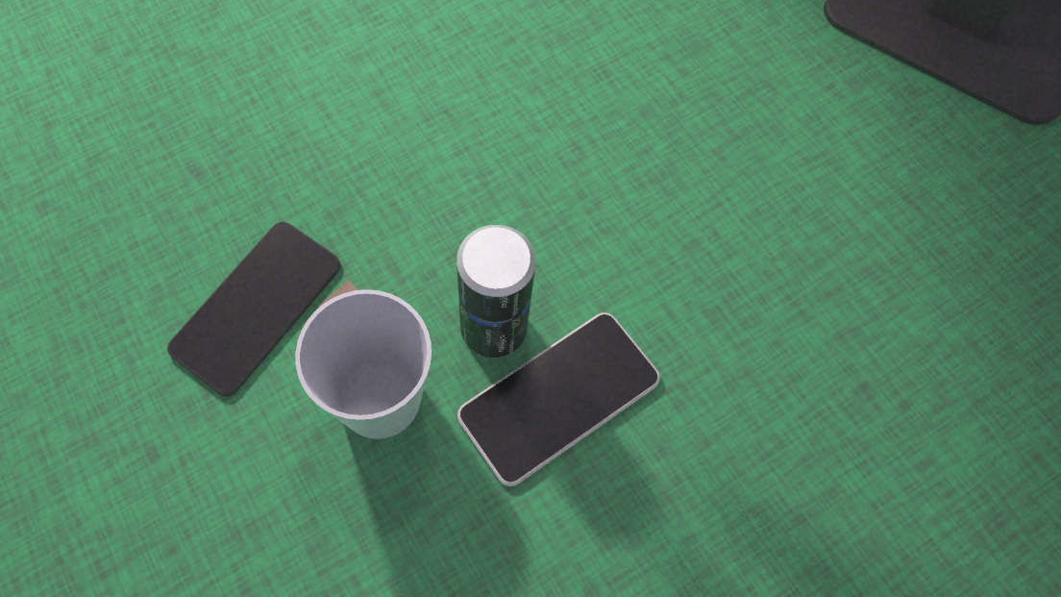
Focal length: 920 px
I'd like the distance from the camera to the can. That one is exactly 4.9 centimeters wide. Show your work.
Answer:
Physical span = 4.9 cm (as stated)
Edges: (458, 291), (531, 291)
Apparent span = 531 - 458 = 73 px
Distance from the camera = focal length · physical span / apparent span = 920 · 4.9 / 73 = 61.8 cm
